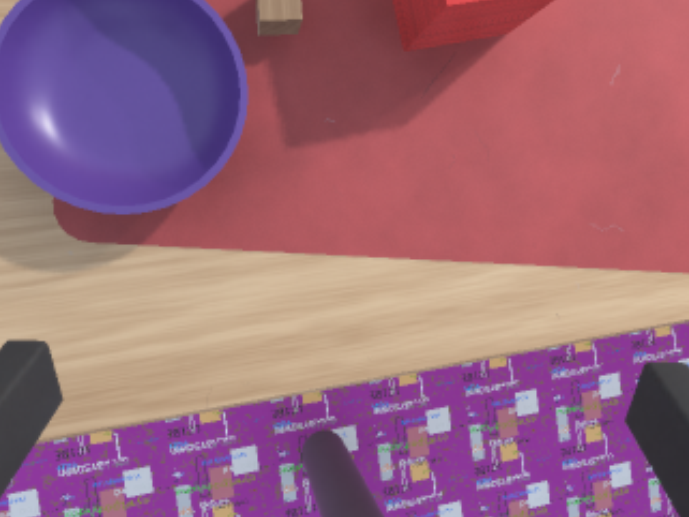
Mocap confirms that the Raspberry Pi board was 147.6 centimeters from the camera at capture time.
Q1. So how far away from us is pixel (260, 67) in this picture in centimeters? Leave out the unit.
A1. 23.6

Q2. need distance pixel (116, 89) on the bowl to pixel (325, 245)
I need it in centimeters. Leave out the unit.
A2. 10.7

